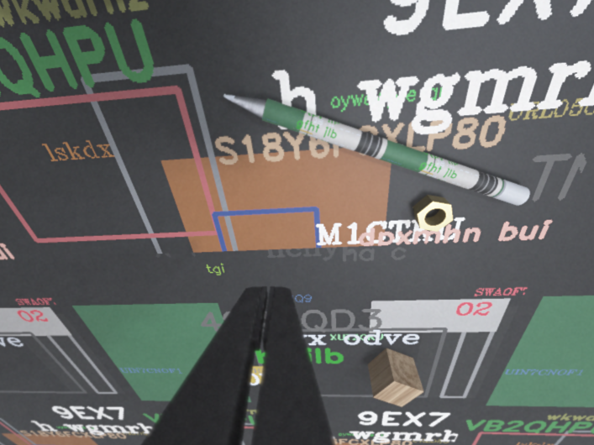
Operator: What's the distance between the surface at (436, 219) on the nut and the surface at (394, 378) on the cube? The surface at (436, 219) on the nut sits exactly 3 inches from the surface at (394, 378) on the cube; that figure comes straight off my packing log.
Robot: 3 inches
